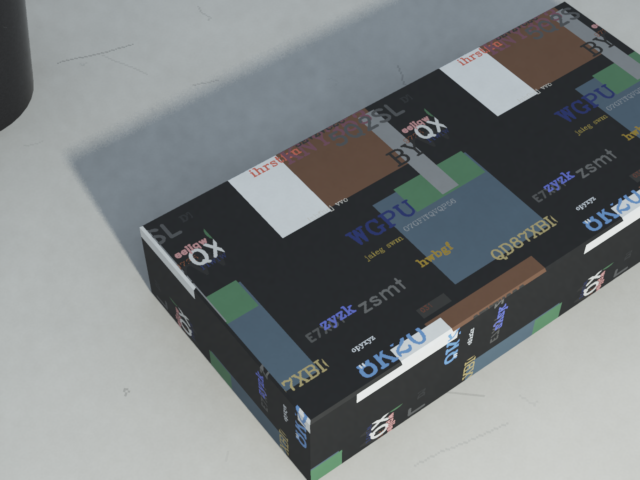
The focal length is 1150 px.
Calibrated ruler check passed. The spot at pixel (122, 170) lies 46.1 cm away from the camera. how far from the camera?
46.1 cm.
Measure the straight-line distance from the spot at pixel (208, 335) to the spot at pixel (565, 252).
12.2 cm.
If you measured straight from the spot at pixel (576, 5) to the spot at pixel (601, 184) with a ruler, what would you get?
15.4 cm.
